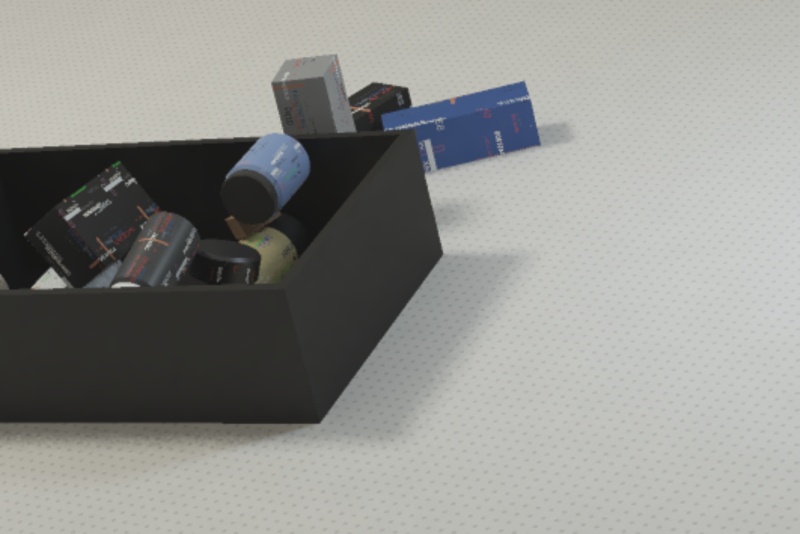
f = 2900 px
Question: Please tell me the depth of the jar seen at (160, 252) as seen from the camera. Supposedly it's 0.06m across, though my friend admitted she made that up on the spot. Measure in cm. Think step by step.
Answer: Real span ≈ 6.6 cm
Edges: (134, 244), (184, 273)
Apparent span = √((184 − 134)² + (273 − 244)²) = 58 px
Distance from the camera = focal length × real span ÷ apparent span = 2900 × 6.6 ÷ 58 = 330.0 cm
